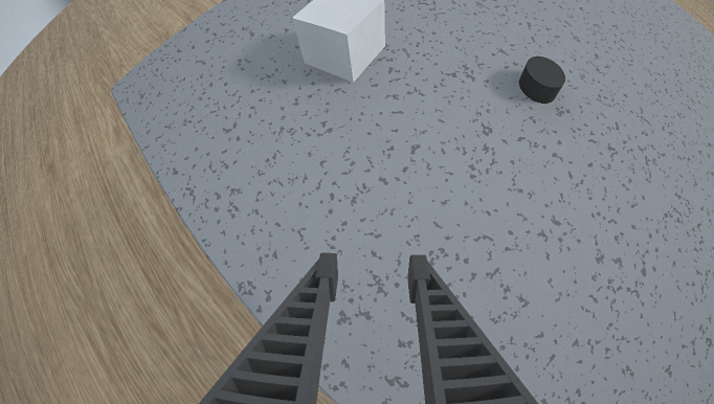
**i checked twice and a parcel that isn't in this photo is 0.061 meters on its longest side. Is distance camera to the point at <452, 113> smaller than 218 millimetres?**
nope

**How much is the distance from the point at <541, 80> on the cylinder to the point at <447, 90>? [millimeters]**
83 millimetres

